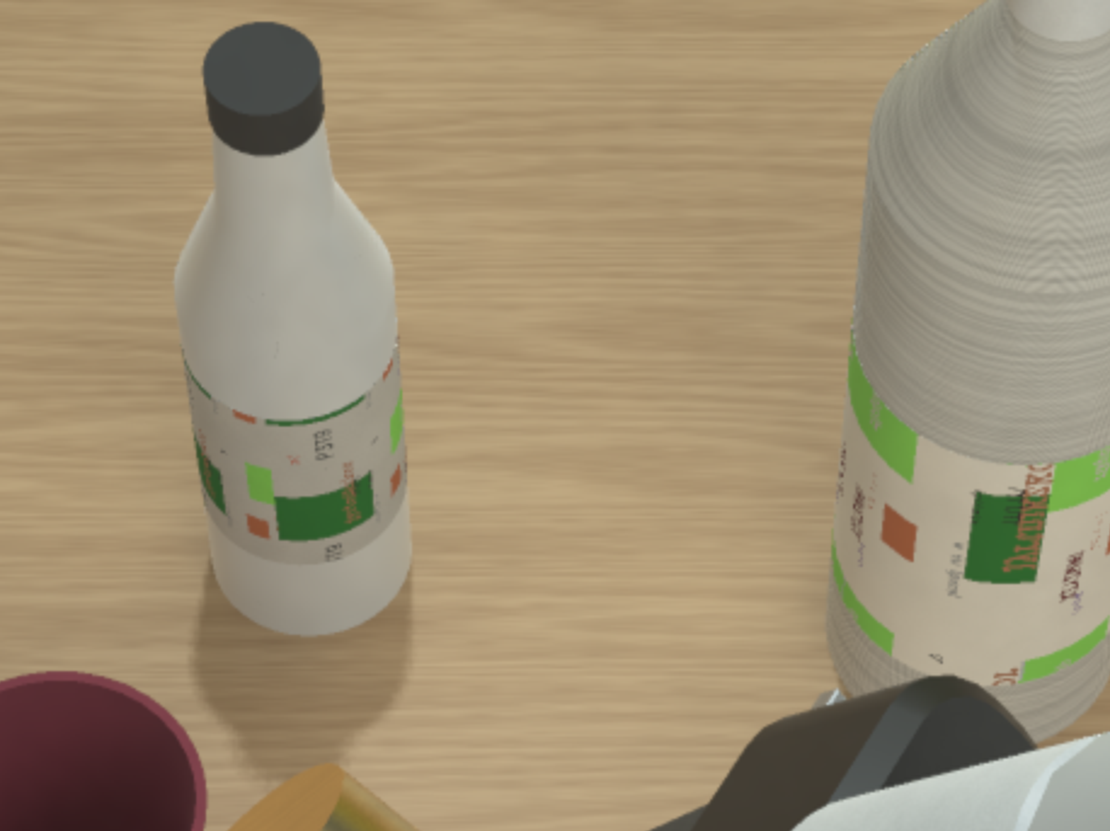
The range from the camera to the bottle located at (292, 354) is 1172 millimeters.
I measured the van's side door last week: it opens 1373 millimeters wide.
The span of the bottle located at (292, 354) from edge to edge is 58 millimeters.
